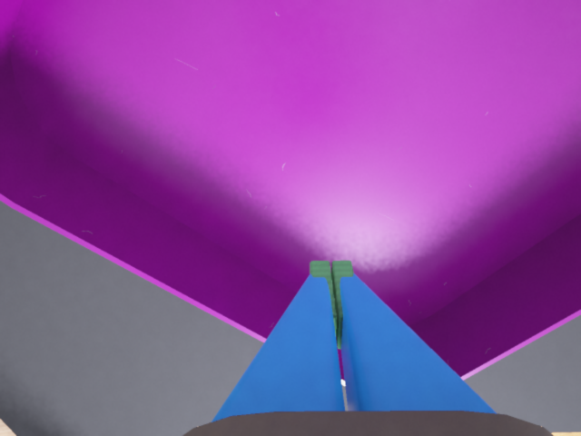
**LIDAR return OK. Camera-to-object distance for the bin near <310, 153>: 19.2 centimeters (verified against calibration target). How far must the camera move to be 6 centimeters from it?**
13.2 centimeters

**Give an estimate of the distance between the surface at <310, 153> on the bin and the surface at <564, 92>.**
12.2 centimeters

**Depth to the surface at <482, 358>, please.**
20.5 centimeters

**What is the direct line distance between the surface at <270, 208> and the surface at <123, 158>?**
8.4 centimeters

